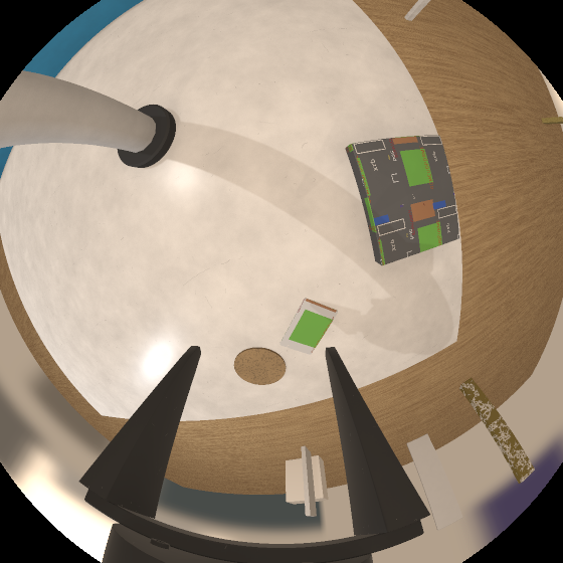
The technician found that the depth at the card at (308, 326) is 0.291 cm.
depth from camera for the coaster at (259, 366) 0.315 meters
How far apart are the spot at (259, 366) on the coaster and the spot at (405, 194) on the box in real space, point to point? 0.323 meters
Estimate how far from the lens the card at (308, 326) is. That 0.291 cm doesn't fit this picture. I'd estimate 0.291 meters.
